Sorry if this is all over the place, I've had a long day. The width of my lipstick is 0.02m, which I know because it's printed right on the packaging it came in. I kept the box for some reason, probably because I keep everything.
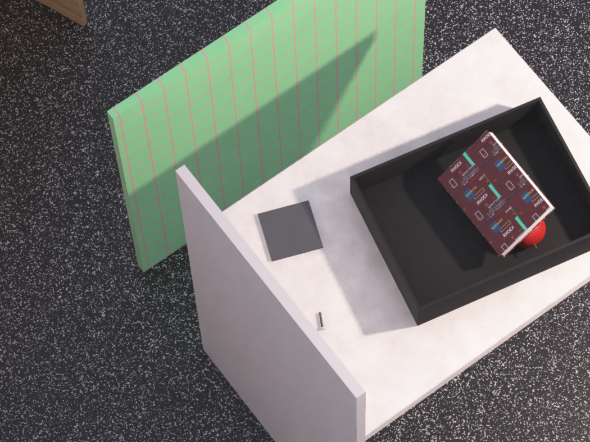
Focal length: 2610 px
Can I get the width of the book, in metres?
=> 0.14m
